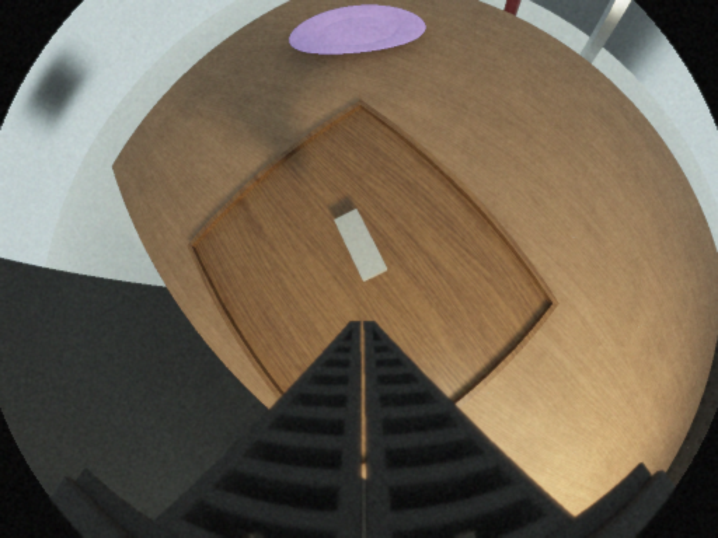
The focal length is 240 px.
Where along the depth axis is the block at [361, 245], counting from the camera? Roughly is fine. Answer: 20 centimeters
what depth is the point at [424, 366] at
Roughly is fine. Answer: 19 centimeters
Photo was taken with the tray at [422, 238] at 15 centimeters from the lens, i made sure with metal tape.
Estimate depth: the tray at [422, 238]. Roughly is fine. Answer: 15 centimeters
